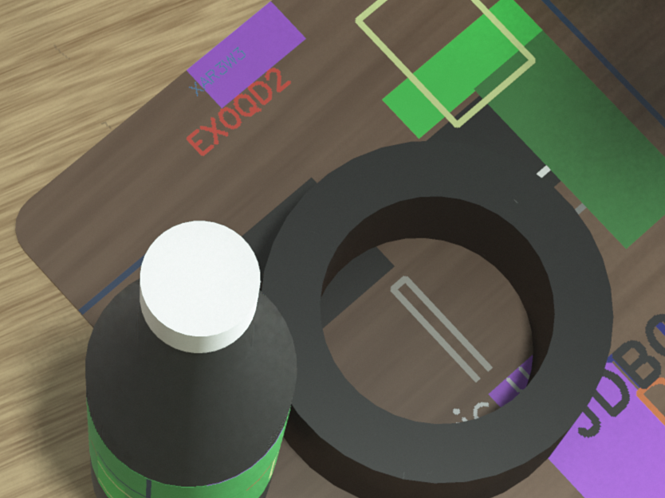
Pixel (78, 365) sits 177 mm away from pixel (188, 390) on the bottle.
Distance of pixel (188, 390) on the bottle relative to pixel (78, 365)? The stated value is 177 mm.
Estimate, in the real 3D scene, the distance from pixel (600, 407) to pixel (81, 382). It comes to 165 mm.
